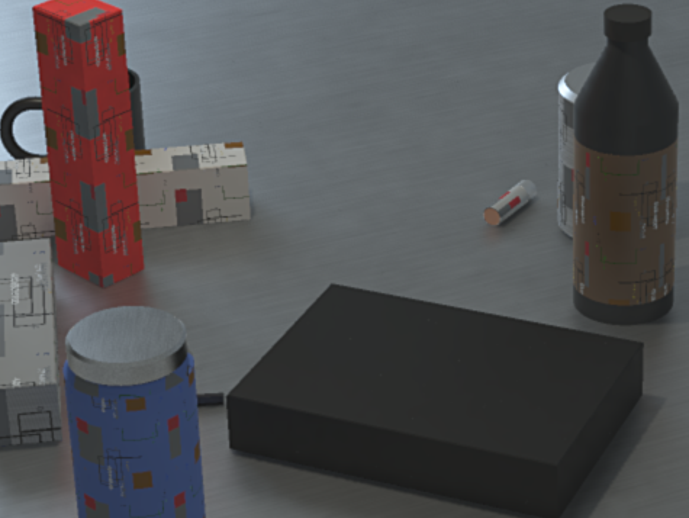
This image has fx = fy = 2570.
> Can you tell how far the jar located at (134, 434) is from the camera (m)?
1.4 m
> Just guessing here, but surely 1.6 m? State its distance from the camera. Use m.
1.4 m
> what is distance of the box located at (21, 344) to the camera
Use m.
1.58 m
